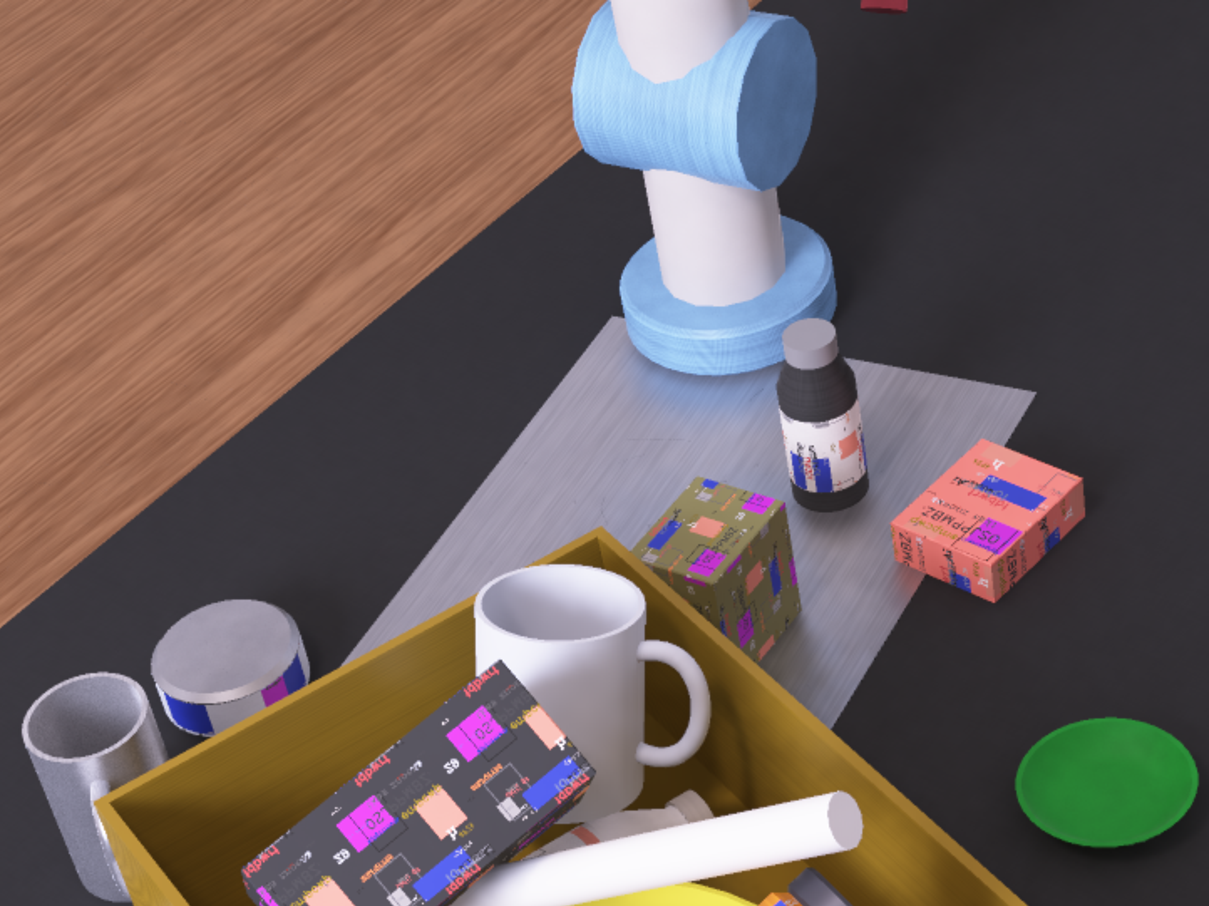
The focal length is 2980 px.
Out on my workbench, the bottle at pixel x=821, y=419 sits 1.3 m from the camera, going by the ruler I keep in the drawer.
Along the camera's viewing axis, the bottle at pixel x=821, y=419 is 1.3 m out.
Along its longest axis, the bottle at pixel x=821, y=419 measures 0.1 m.
